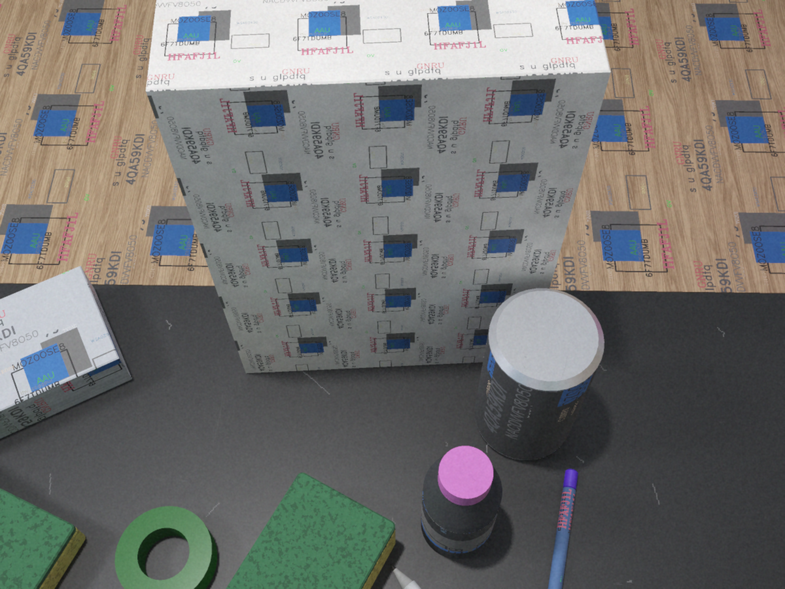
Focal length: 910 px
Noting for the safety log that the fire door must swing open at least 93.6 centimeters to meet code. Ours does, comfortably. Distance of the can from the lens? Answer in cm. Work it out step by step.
Actual size ≈ 6.4 cm
Edge pixels: (485, 352), (585, 396)
Apparent size = √((585 - 485)² + (396 - 352)²) = 109 px
Distance = focal length · actual size / apparent size = 910 · 6.4 / 109 = 53.4 cm
